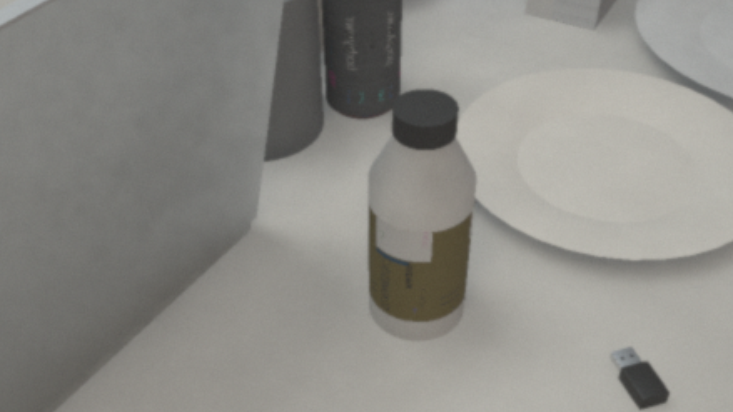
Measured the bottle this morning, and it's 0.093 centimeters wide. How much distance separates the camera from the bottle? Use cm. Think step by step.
0.093 centimeters can't be right, so I'll go by the picture.
Physical size ≈ 4.9 cm
Edges: (369, 214), (473, 214)
Apparent size = 473 - 369 = 104 px
Focal length ≈ 880 px
Depth = focal length × physical size / apparent size = 880 × 4.9 / 104 = 41.5 cm
